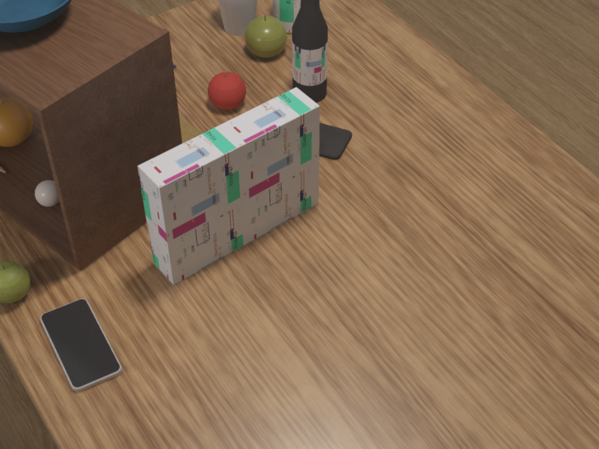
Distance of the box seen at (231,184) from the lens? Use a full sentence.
The camera is separated from the box seen at (231,184) by 1.43 m.

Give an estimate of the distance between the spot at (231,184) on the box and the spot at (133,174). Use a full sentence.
The straight-line distance between the spot at (231,184) on the box and the spot at (133,174) is 0.16 m.

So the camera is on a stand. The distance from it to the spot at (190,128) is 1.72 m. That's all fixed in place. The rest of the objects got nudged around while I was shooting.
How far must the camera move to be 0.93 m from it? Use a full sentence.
Going by the figure you gave, it's 0.79 m.

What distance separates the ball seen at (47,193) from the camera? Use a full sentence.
The ball seen at (47,193) has a depth from the camera of 1.55 m.

